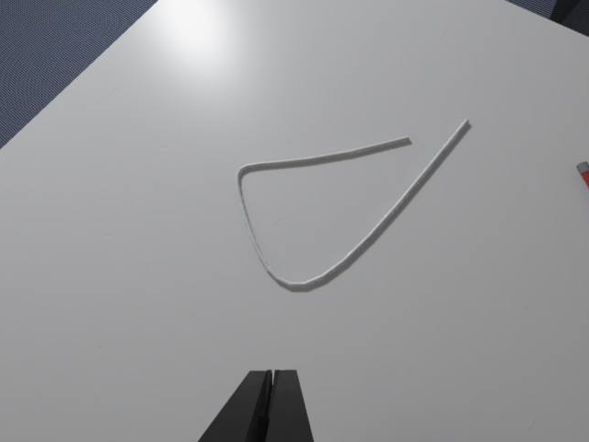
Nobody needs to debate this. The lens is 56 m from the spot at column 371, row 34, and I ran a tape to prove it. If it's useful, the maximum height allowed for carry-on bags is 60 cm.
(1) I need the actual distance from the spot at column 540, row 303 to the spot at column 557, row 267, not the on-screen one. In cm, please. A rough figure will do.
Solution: I'd say 4 cm.
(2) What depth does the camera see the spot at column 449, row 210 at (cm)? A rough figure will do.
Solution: Roughly 47 cm from the viewpoint.
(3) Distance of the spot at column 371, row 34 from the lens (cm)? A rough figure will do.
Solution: That 56 m doesn't fit this picture. I'd estimate 56 cm.
